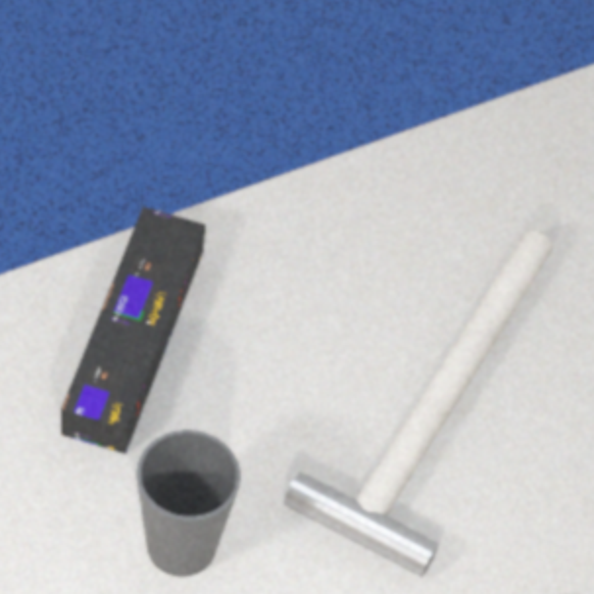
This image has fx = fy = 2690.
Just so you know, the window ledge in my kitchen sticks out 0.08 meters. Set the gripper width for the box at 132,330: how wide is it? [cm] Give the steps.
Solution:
Distance from the camera ≈ 192.5 cm
Edges: (98, 316), (168, 343)
Span in pixels = √((168 - 98)² + (343 - 316)²) = 75 px
True span = distance from the camera × span in pixels / focal length = 192.5 × 75 / 2690 = 5.4 cm
